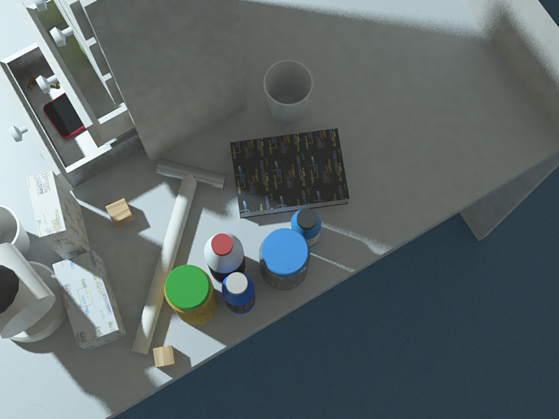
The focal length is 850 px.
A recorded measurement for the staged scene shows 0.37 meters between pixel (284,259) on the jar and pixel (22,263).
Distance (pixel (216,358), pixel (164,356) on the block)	0.67 meters
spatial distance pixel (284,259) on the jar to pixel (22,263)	0.37 meters
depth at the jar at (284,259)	1.22 meters
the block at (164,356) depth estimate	1.28 meters
